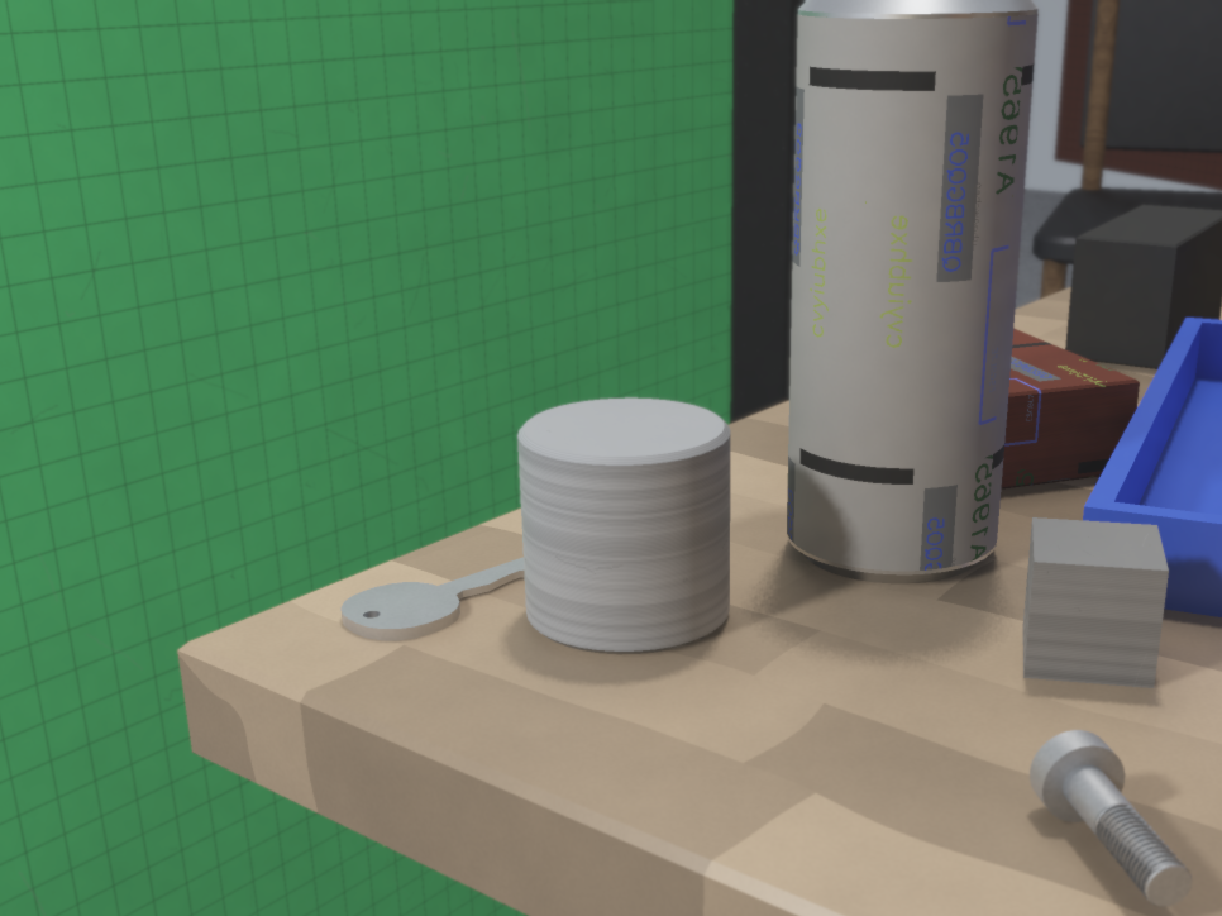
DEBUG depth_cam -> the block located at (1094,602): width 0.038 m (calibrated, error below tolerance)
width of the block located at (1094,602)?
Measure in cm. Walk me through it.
Real size ≈ 3.8 cm (your figure)
There's nothing to calculate: the width is 3.8 cm.
